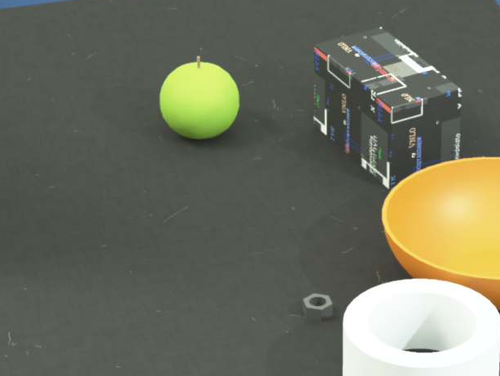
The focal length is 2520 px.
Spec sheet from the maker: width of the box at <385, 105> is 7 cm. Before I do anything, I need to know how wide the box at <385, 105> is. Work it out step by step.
Actual span: about 7.0 cm (your figure)
Answer: 7.0 cm
